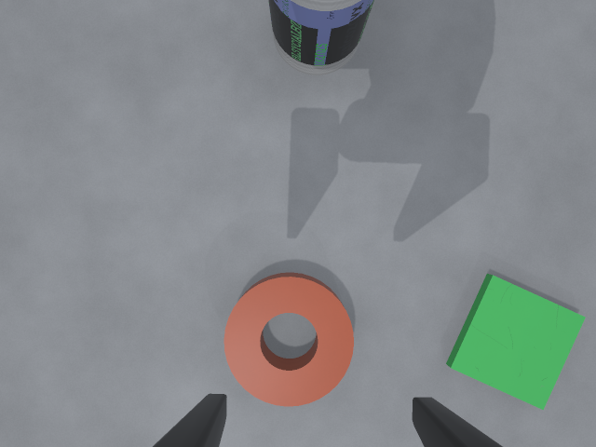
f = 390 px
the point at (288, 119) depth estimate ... 9.2 inches
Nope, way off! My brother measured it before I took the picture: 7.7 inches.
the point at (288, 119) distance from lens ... 7.7 inches
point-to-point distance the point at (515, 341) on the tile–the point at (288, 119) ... 6.1 inches
